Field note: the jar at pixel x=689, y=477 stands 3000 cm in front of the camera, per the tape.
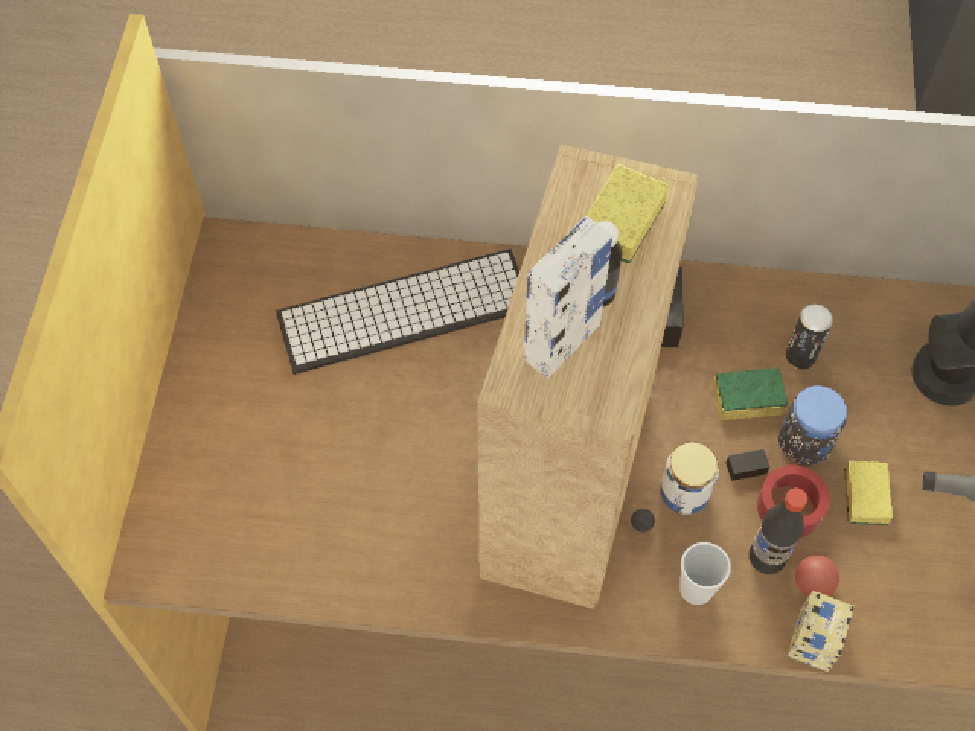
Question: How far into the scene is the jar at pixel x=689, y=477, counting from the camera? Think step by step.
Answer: 3000 cm can't be right, so I'll go by the picture.
True span ≈ 8.0 cm
Opposite edges: (664, 471), (714, 484)
Span in the image = √((714 − 664)² + (484 − 471)²) = 52 px
Focal length ≈ 1330 px
Distance from the camera = focal length × true span ÷ span in the image = 1330 × 8.0 ÷ 52 = 204.6 cm
